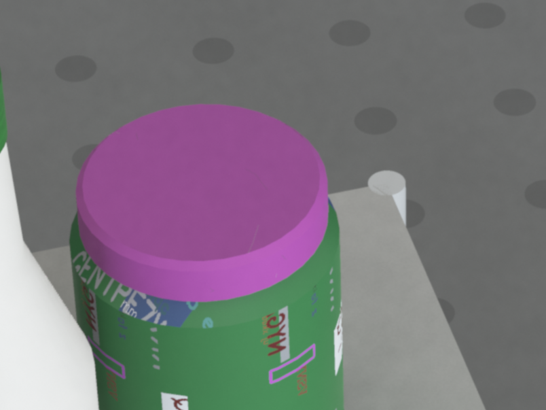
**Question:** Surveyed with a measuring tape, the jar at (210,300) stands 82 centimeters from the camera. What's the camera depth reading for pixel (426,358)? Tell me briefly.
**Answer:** It's 91.3 centimeters away.

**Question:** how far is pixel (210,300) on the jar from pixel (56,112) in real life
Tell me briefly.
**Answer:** Straight line: 47.8 centimeters.

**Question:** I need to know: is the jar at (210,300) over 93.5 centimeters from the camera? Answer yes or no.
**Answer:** No

